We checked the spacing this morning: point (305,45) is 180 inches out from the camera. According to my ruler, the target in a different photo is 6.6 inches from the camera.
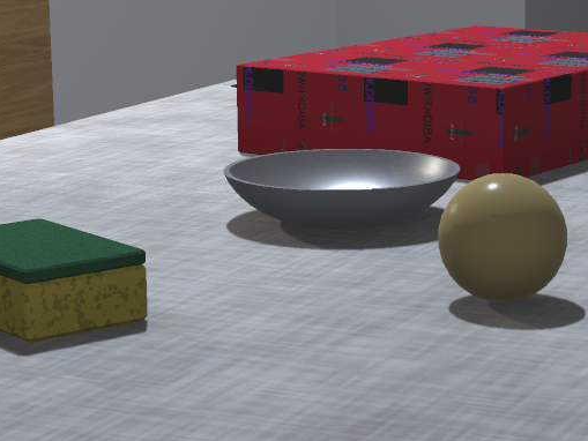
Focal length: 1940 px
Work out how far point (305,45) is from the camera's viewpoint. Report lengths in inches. 180 inches
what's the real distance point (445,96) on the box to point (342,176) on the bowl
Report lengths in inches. 3.8 inches
